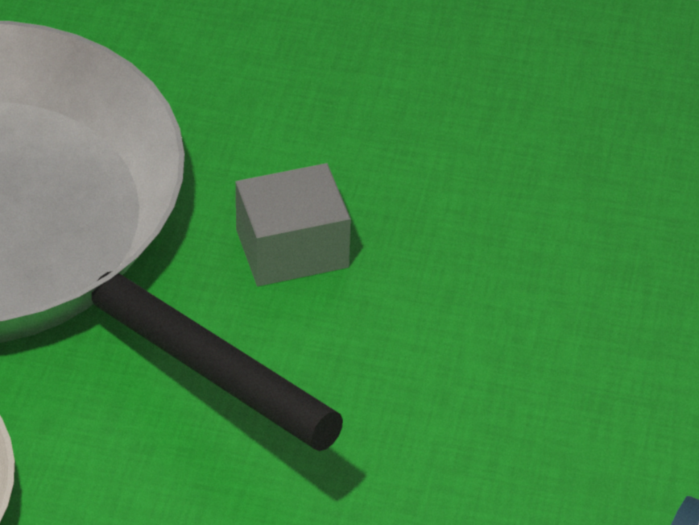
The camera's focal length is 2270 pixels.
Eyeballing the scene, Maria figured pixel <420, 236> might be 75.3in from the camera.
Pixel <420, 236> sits 51.5in from the camera.
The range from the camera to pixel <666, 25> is 56.5in.
